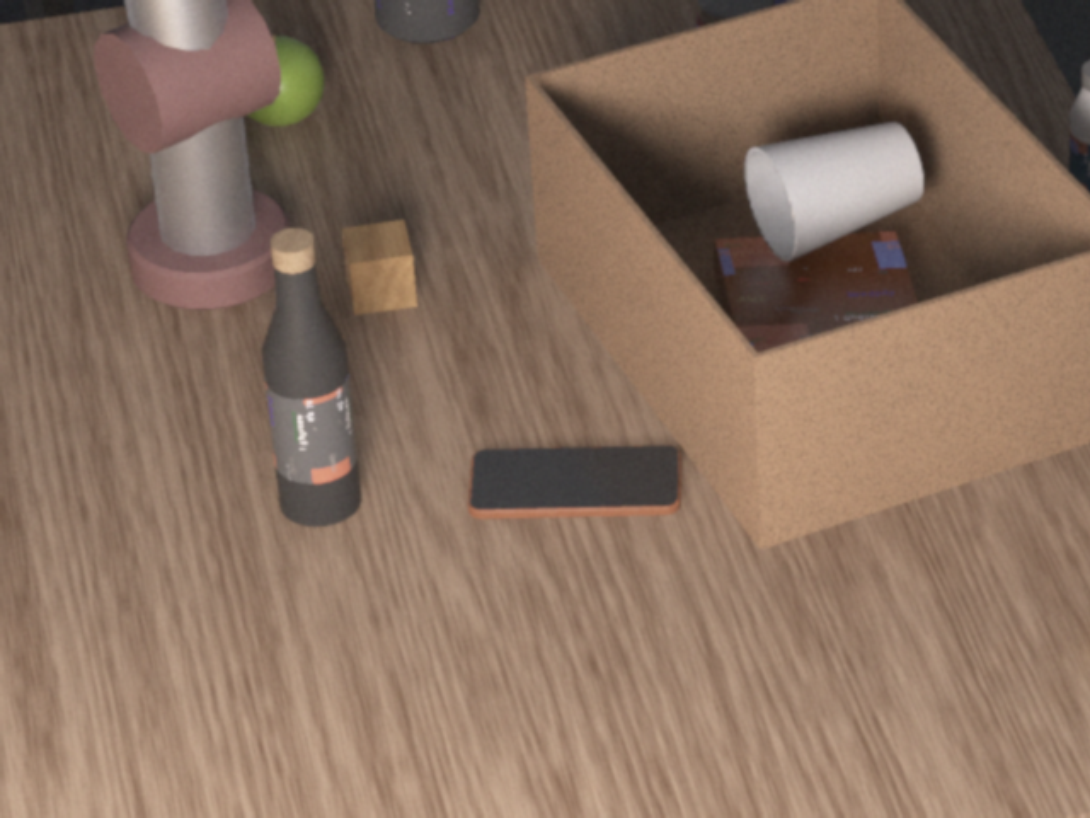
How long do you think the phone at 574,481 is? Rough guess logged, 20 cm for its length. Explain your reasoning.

Depth ≈ 313.4 cm
Edge pixels: (468, 484), (679, 480)
Size in pixels = √((679 - 468)² + (484 - 480)²) = 211 px
Focal length ≈ 4330 px
True size = depth × size in pixels / focal length = 313.4 × 211 / 4330 = 15.3 cm
